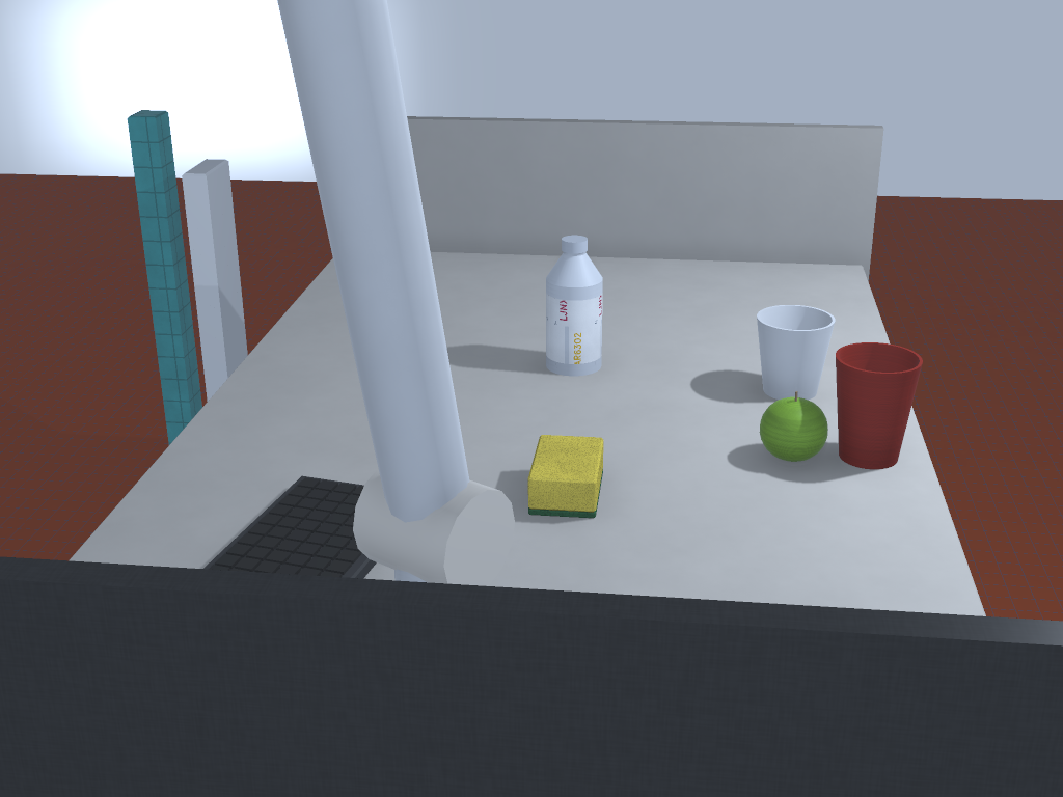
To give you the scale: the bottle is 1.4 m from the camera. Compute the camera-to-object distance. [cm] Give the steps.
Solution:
Depth = 140.0 cm (as stated)
Answer: 140.0 cm
